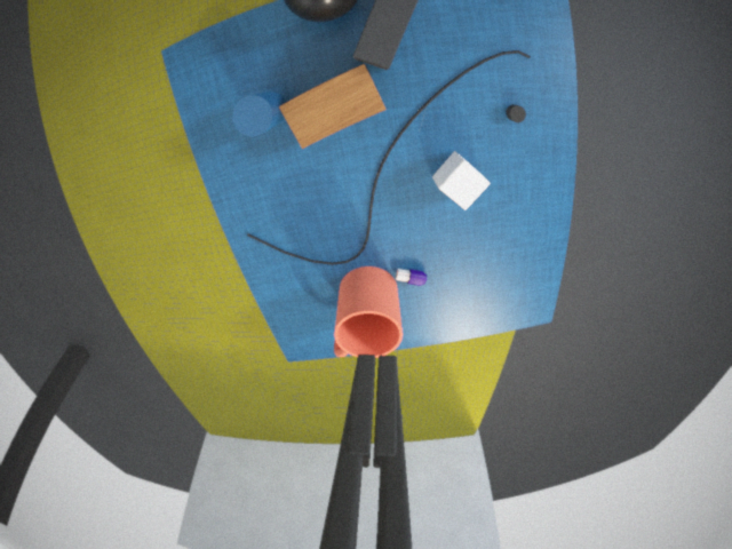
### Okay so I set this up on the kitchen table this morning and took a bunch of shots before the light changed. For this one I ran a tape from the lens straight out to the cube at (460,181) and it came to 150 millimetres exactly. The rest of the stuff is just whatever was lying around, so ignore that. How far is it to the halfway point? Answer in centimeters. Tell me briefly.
That comes to 7.5 cm.

